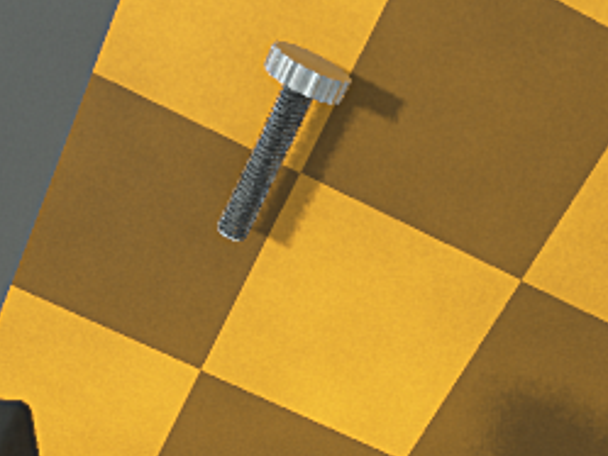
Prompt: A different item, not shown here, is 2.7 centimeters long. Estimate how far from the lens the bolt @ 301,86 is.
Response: 15.9 centimeters.

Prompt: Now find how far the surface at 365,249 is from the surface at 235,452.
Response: 5.4 centimeters.

